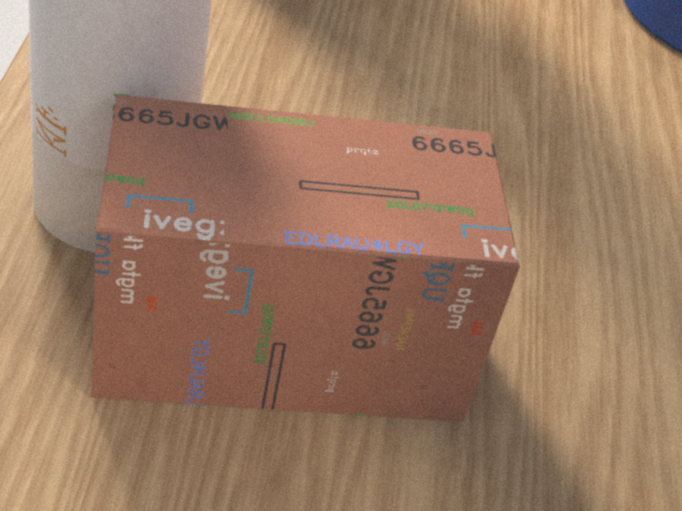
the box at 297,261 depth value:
14.1 inches
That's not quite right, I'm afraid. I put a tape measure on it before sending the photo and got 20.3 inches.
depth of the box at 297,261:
20.3 inches
